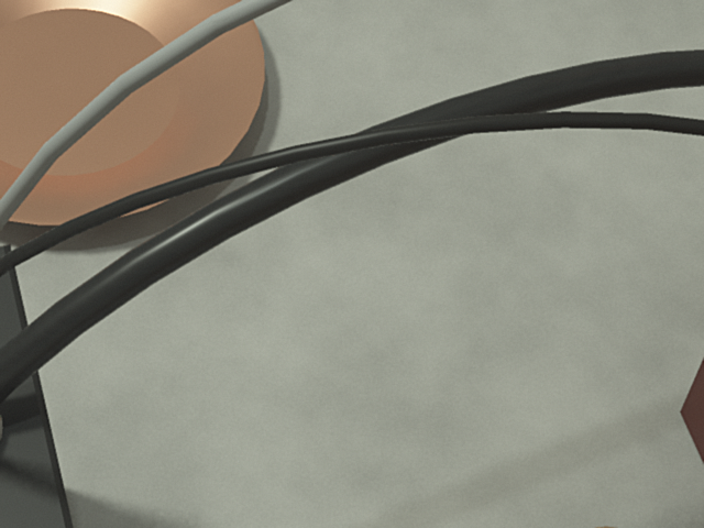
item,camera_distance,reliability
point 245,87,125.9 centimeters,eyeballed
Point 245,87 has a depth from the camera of 68.8 centimeters.
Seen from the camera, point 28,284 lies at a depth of 64.8 centimeters.
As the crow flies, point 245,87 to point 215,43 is 3.1 centimeters.
